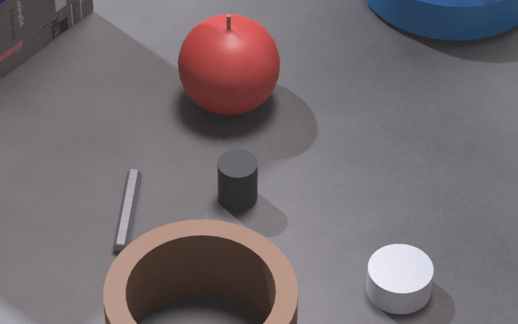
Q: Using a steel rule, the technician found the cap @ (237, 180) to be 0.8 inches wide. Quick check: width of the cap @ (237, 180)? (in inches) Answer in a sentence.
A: In reality, the cap @ (237, 180) is 0.8 inches wide.
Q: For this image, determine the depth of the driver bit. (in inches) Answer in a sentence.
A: The z-distance from the camera to the driver bit is 36.8 inches.
